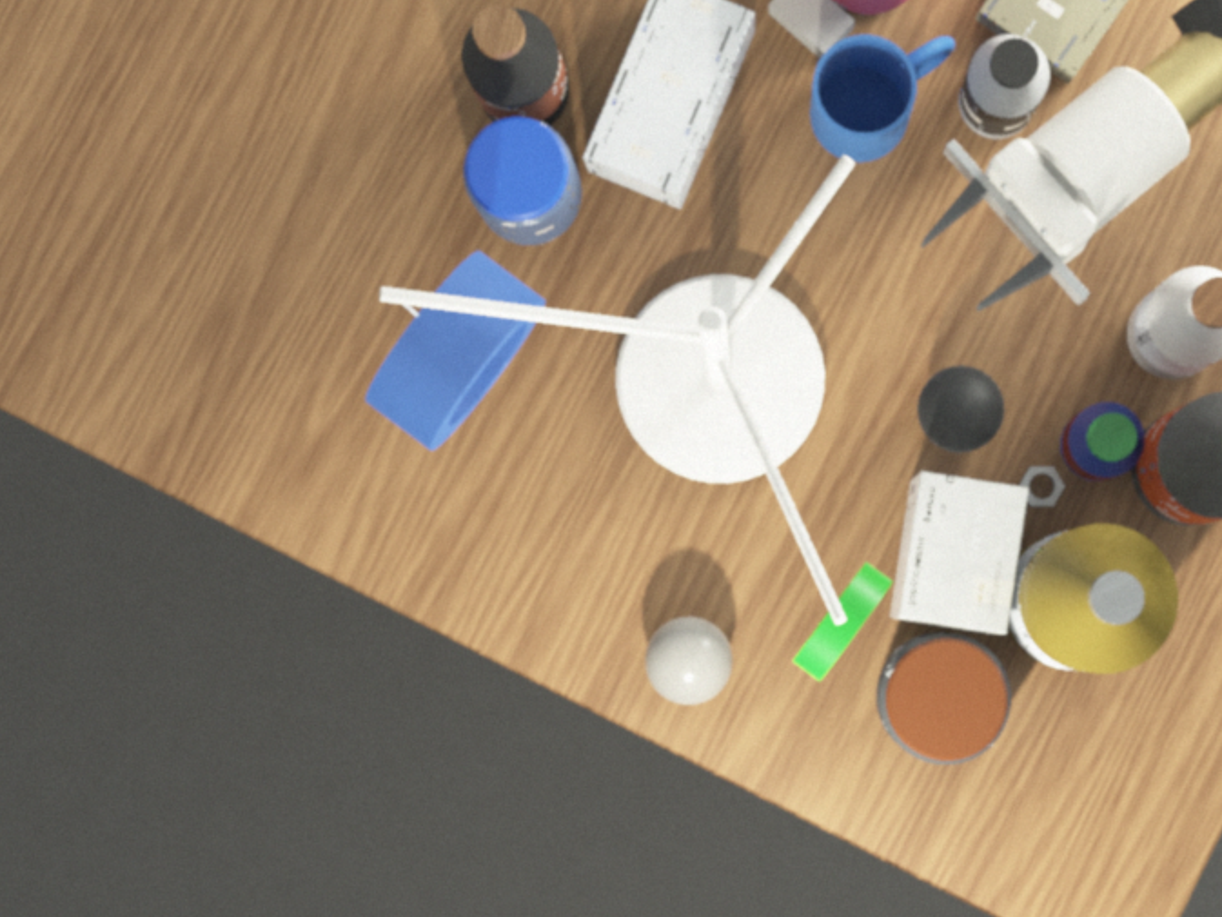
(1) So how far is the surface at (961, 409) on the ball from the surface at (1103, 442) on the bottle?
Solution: Estimated: 0.1 metres.
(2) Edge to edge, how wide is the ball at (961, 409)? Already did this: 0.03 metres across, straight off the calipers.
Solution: 0.03 metres
